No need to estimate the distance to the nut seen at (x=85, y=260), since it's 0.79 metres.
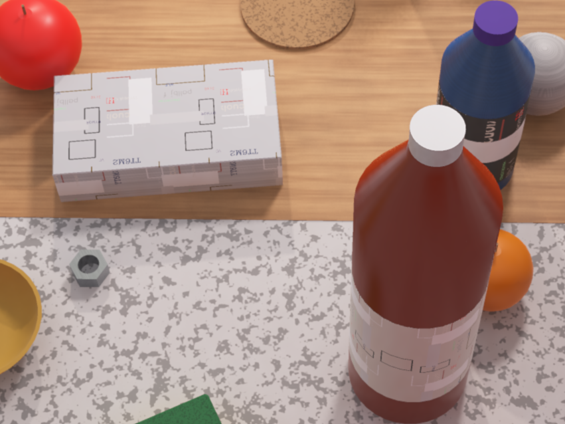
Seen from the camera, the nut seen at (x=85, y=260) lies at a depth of 0.79 metres.
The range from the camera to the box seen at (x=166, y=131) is 0.804 metres.
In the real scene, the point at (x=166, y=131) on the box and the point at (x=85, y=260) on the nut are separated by 0.09 metres, point to point.
